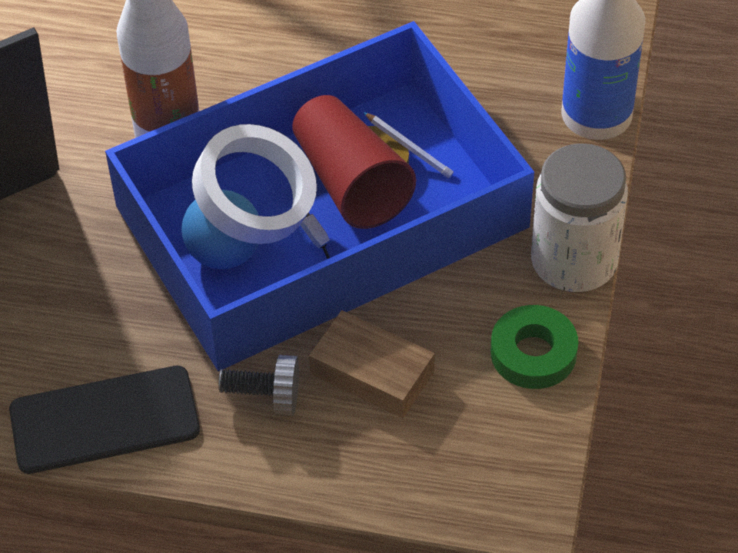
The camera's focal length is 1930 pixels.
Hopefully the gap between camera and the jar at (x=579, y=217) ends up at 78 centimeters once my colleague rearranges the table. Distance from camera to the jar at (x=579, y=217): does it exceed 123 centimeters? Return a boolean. true
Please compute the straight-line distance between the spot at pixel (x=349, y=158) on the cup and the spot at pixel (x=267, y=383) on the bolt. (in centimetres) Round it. I get 20 centimeters.
